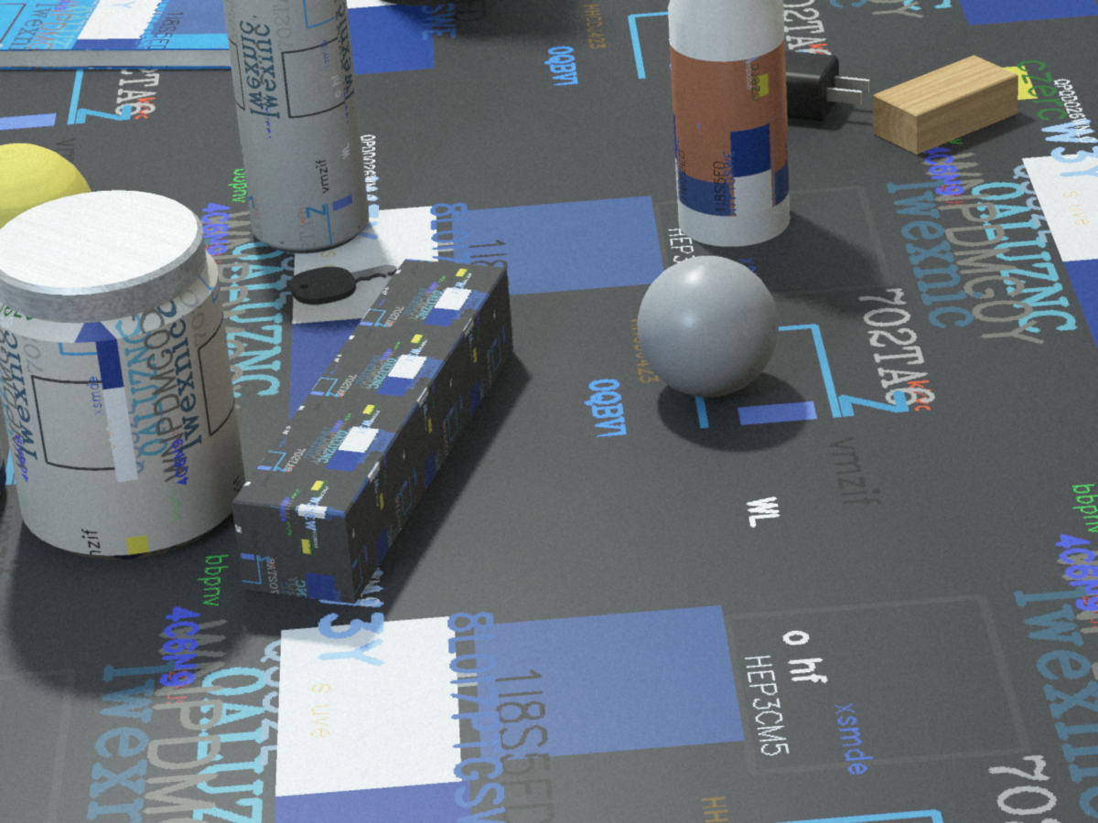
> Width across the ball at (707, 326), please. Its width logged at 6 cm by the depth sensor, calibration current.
6 cm.
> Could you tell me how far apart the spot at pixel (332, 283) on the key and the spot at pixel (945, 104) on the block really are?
32 cm.
